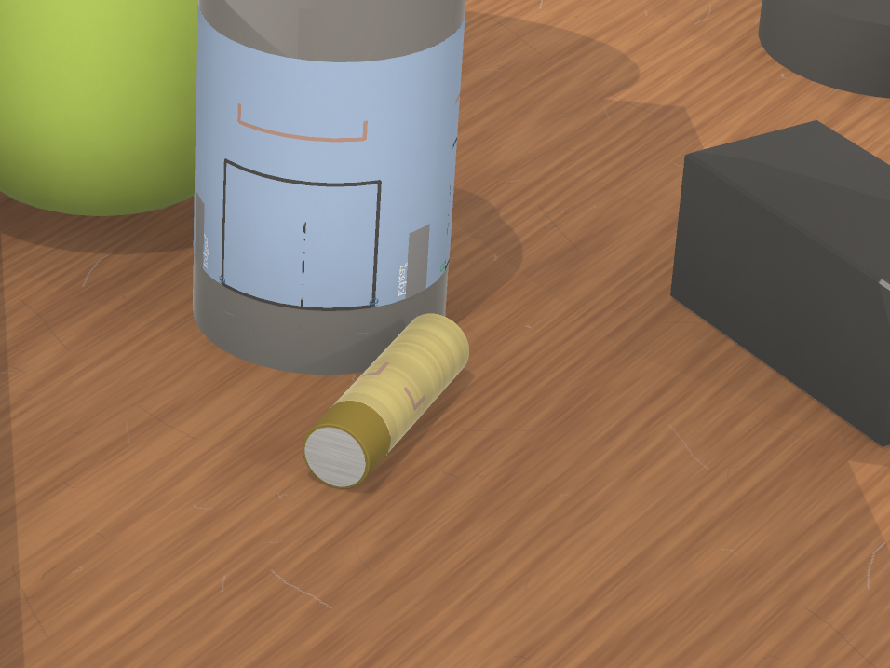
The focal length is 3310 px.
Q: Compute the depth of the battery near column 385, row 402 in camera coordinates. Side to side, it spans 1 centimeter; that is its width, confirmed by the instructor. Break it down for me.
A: True size ≈ 1.0 cm (as stated)
Edge pixels: (359, 376), (412, 424)
Apparent size = sqrt((412 - 359)^2 + (424 - 376)^2) = 72 px
Depth = focal length * true size / apparent size = 3310 * 1.0 / 72 = 46.0 cm
